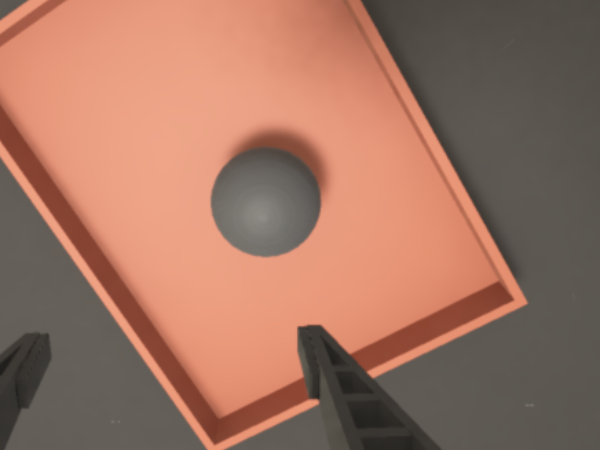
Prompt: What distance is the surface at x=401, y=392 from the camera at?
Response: About 467 mm.

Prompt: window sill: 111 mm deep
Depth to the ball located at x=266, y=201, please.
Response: About 348 mm.

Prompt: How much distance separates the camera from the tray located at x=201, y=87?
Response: About 392 mm.

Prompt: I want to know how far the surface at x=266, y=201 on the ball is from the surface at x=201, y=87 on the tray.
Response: About 96 mm.

